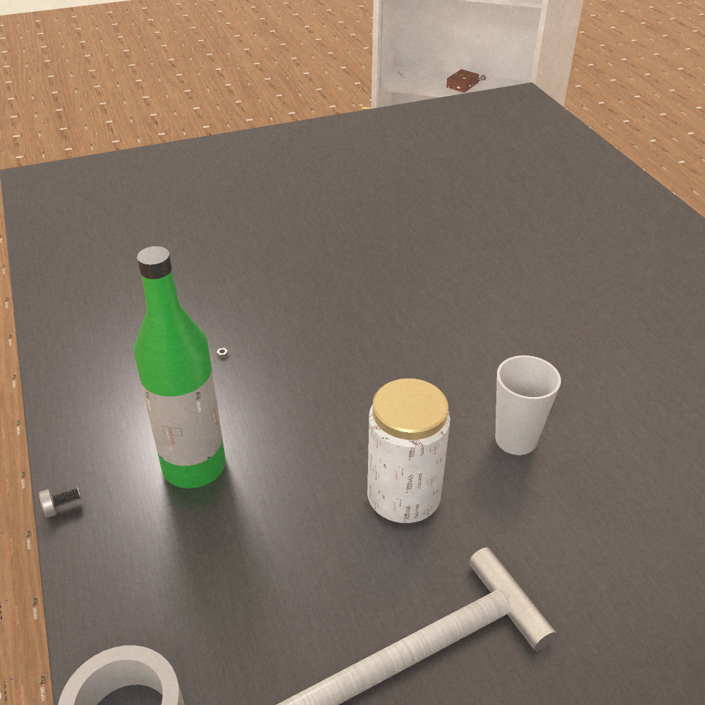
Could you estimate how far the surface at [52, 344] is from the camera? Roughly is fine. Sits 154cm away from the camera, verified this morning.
154cm

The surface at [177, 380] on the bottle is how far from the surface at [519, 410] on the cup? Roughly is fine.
52cm

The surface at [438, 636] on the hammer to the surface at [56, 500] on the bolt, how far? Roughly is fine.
60cm

